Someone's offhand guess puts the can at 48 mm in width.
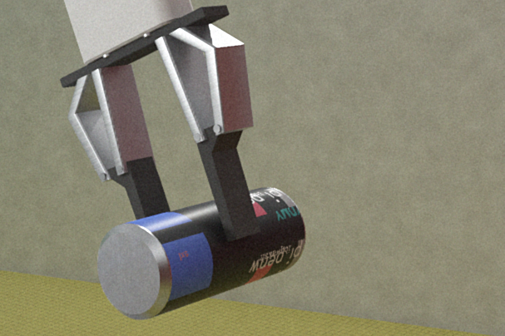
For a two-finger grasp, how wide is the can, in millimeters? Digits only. 52
